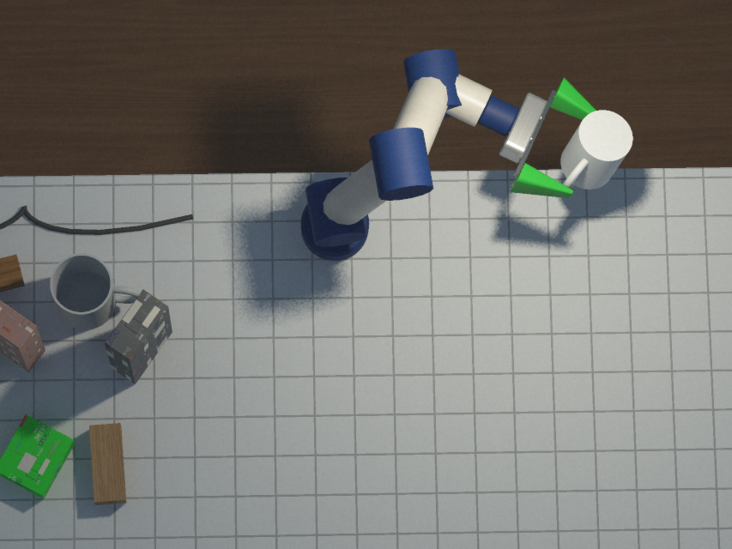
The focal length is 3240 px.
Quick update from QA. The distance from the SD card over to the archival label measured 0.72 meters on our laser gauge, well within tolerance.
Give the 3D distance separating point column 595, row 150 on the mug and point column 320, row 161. 0.98 meters
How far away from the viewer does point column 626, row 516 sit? 4.27 meters
